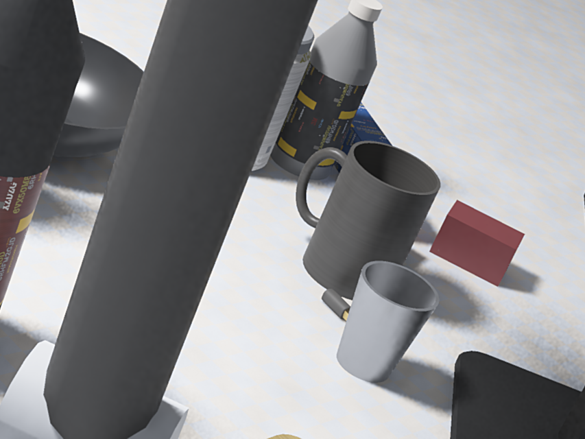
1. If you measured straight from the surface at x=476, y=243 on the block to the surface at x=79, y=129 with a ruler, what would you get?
400 mm
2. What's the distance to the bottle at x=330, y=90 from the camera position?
1532 mm
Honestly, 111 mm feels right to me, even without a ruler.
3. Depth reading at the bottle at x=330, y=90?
1532 mm
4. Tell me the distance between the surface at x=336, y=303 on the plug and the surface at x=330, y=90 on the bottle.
252 mm
